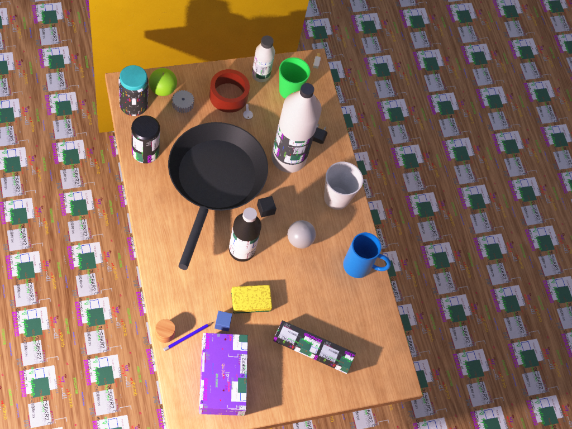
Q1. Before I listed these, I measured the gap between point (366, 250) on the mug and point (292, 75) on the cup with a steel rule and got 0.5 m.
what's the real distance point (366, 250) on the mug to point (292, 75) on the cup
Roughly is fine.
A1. A string stretched from point (366, 250) on the mug to point (292, 75) on the cup would measure 0.5 m.

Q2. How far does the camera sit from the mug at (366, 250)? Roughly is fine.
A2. The z-distance from the camera to the mug at (366, 250) is 2.3 m.

